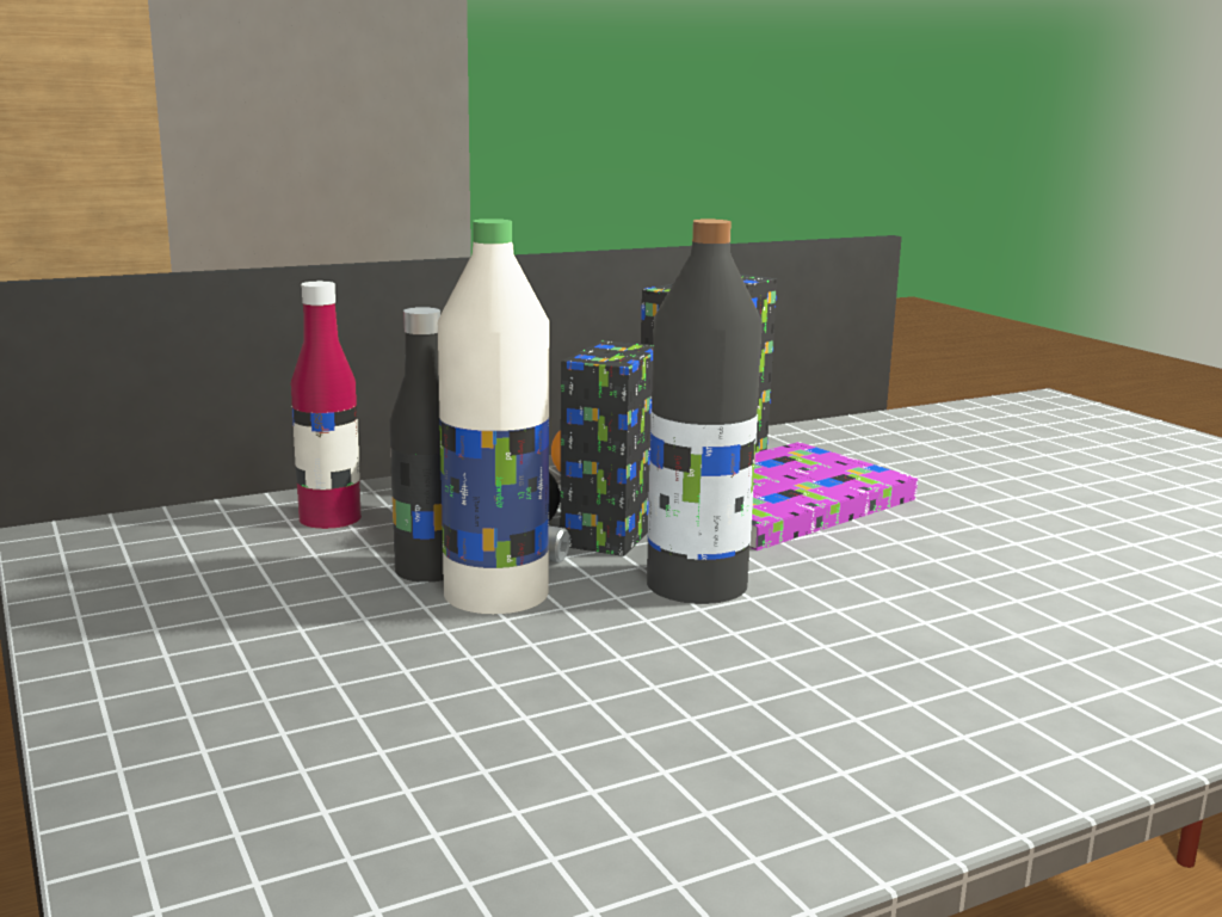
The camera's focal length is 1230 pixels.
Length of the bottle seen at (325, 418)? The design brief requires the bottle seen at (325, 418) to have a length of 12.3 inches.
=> 9.3 inches
